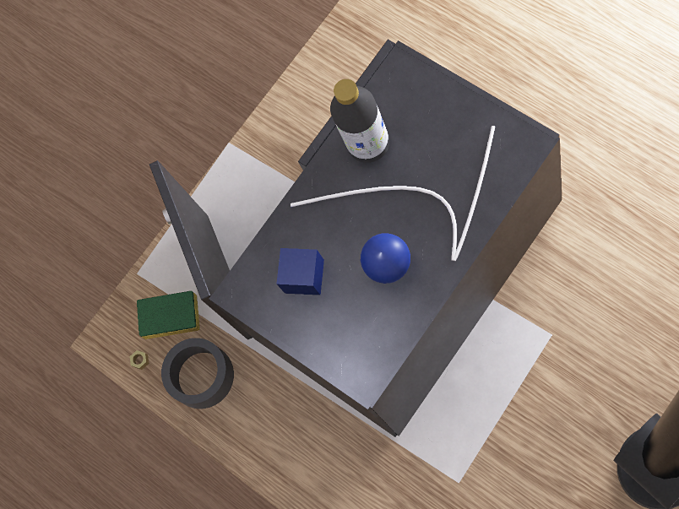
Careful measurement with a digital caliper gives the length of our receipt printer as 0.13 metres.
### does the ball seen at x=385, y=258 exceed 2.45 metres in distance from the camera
No.

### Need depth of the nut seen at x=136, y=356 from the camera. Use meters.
Roughly 1.99 metres from the viewpoint.

